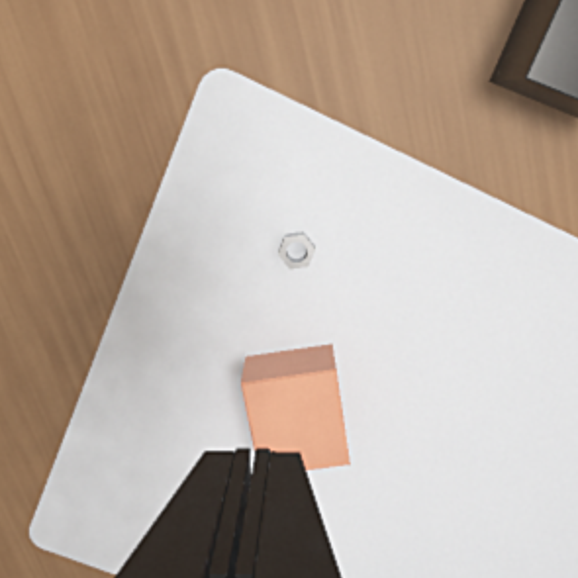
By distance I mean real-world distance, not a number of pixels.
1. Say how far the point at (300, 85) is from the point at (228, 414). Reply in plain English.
Just about 17.3 cm.
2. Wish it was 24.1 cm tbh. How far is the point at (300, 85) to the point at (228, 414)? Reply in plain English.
That's roughly 17.3 cm.
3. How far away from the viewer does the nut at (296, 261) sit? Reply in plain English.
Depth: 31.5 cm.
